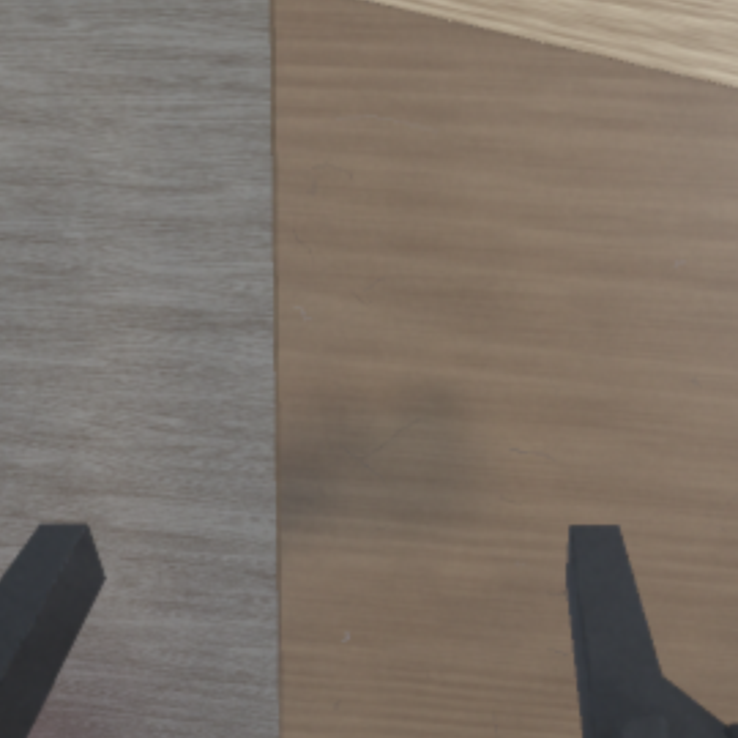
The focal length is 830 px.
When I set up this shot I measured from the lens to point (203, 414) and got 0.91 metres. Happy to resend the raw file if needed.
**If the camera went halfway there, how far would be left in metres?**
0.455 metres

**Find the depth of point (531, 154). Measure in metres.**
approximately 0.136 metres

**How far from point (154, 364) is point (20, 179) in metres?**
approximately 0.228 metres

